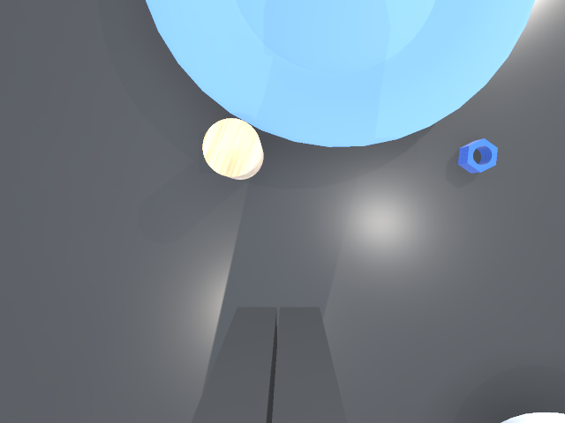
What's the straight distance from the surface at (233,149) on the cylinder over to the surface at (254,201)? 4.9 centimeters.
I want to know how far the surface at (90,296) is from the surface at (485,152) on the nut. 28.7 centimeters.
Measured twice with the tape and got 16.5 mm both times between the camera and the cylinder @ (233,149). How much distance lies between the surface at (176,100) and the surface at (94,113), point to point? 5.4 centimeters.
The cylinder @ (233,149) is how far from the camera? Roughly 16.5 centimeters. The 16.5 mm figure must have the wrong number or unit.
